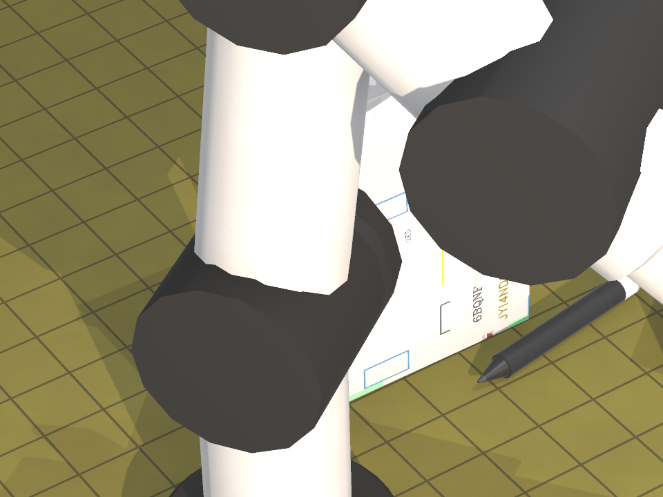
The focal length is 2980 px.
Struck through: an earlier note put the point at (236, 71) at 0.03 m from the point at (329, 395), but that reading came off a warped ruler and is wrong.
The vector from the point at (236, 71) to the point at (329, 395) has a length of 0.19 m.
